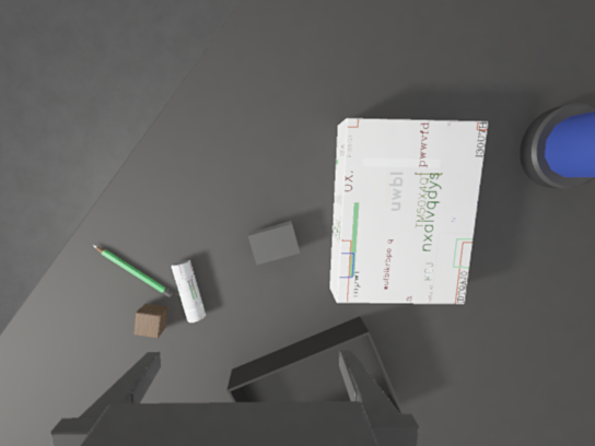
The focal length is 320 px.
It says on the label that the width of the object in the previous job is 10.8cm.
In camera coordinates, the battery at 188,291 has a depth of 35.8cm.
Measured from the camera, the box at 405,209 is 33.4cm away.
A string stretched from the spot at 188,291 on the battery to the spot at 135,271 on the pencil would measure 7cm.
